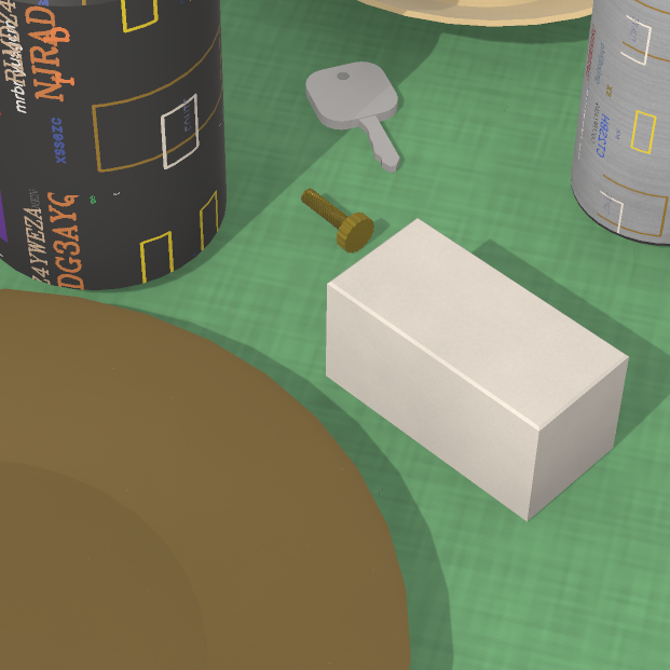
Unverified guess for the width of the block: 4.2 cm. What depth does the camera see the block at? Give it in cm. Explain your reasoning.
Actual size ~ 5.1 cm
Opposite edges: (415, 440), (525, 289)
Size in pixels = sqrt((525 - 415)**2 + (440 - 289)**2) = 187 px
Focal length ~ 2080 px
Distance = focal length * actual size / size in pixels = 2080 * 5.1 / 187 = 56.7 cm
